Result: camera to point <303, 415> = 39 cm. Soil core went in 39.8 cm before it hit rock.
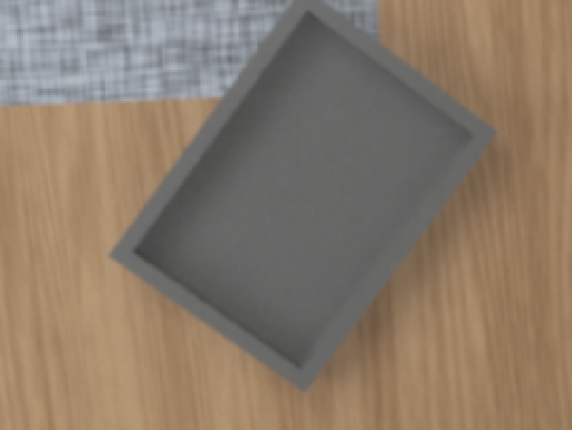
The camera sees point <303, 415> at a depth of 39 cm.
